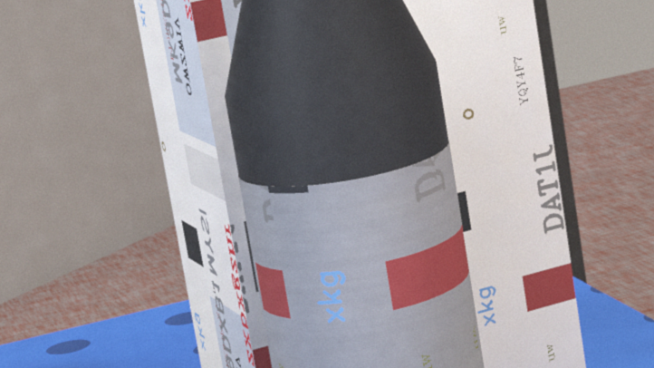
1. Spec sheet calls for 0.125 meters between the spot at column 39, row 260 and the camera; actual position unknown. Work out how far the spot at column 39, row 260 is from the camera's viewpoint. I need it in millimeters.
4506 mm
